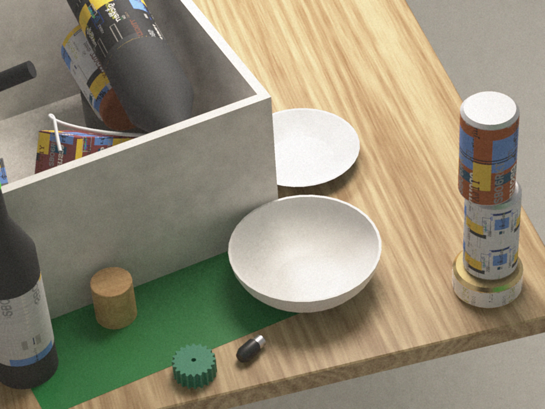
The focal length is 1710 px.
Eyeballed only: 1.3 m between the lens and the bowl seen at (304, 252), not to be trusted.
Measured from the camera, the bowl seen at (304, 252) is 2.15 m away.
